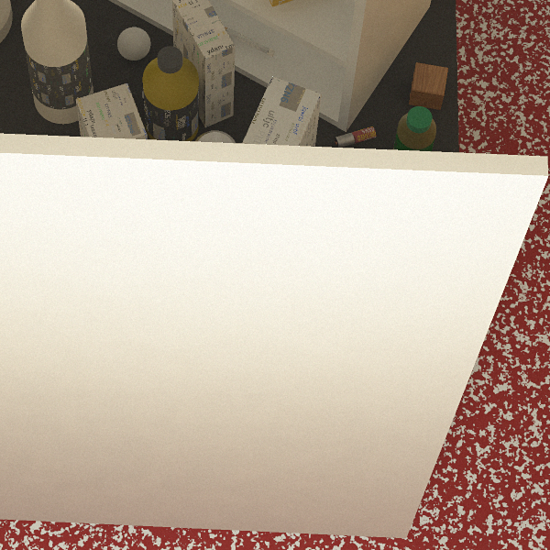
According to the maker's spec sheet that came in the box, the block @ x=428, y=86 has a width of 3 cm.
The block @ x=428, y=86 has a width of 3 cm.
